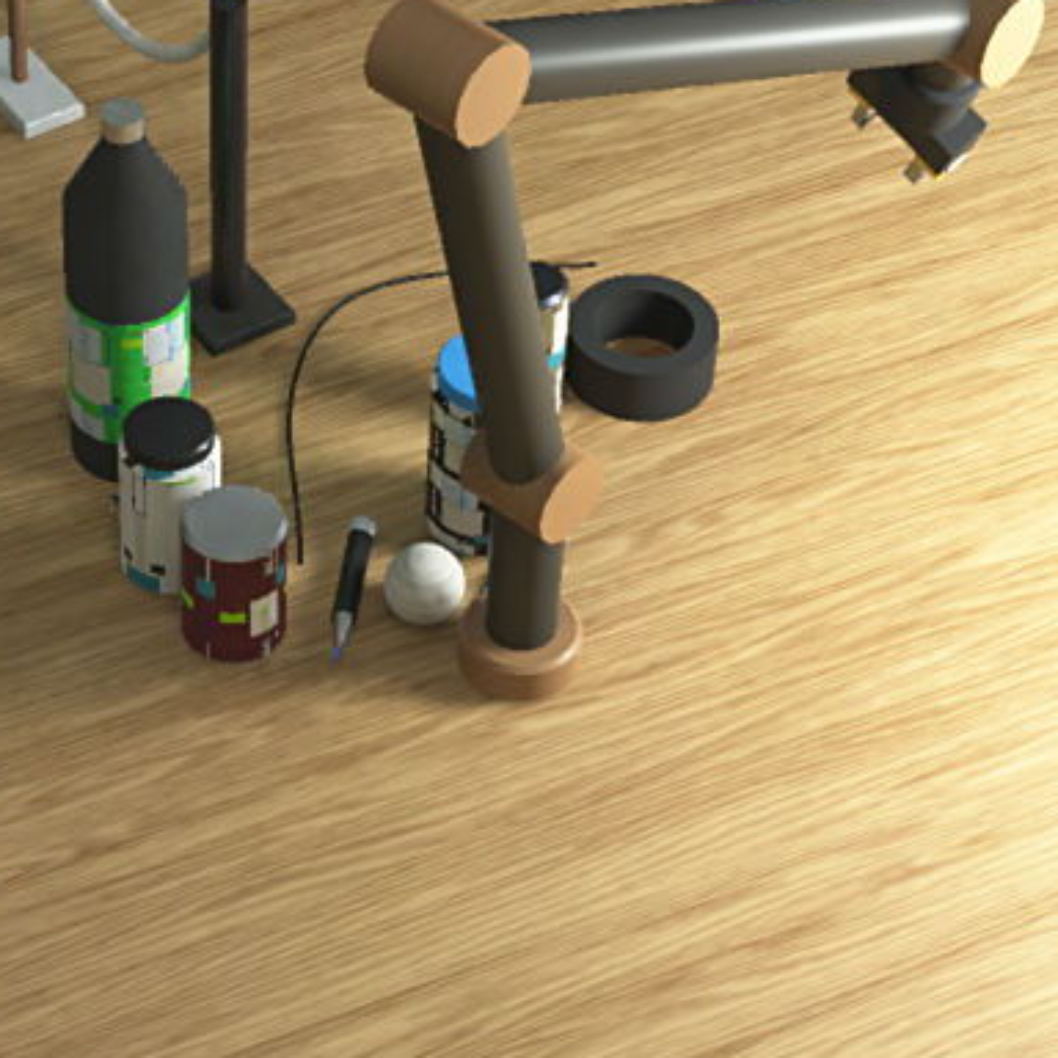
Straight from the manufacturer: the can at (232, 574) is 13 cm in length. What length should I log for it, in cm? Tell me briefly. According to the information above, 13 cm.
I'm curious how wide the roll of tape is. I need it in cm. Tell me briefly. 12 cm
